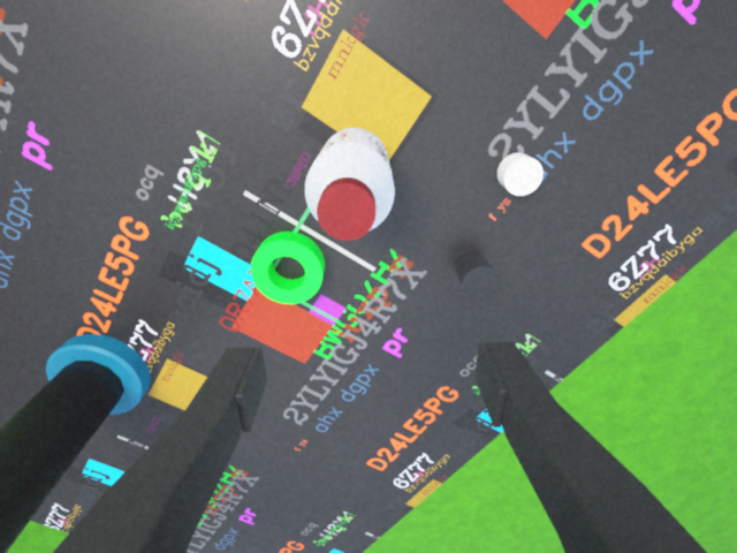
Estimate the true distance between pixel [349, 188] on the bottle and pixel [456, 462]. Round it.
Roughly 40 cm
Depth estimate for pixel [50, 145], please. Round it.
Roughly 30 cm
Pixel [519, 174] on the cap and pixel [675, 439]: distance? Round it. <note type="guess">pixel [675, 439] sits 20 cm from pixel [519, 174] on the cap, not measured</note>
Roughly 213 cm
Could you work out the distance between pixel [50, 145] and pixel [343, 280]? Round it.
Roughly 25 cm
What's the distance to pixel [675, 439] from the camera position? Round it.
Roughly 178 cm
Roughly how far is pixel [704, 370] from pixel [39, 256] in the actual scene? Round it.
Roughly 211 cm
